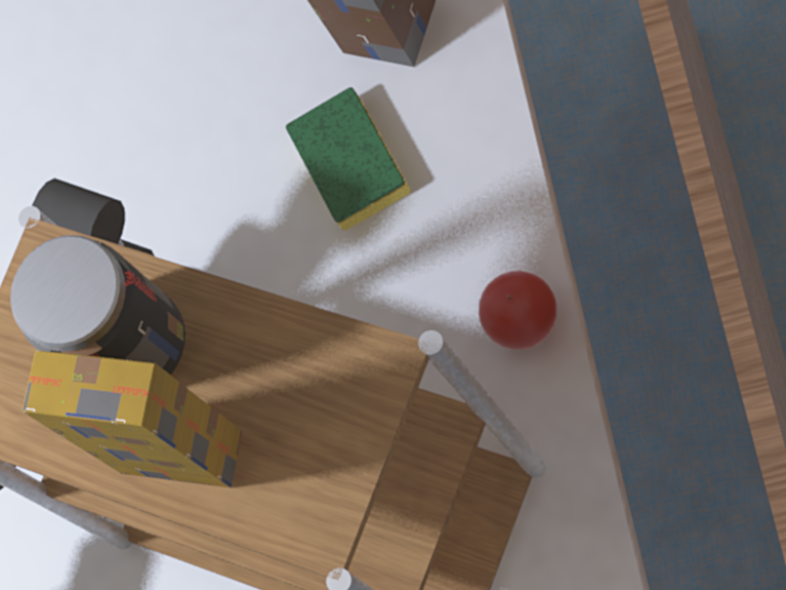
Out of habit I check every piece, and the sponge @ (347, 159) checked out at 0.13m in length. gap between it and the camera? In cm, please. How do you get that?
Actual size ≈ 13.0 cm, as given
Edge pixels: (317, 105), (376, 211)
Size in the image = sqrt((376 - 317)^2 + (211 - 105)^2) = 121 px
Focal length ≈ 2230 px
Depth = focal length * actual size / size in the image = 2230 * 13.0 / 121 = 239.6 cm
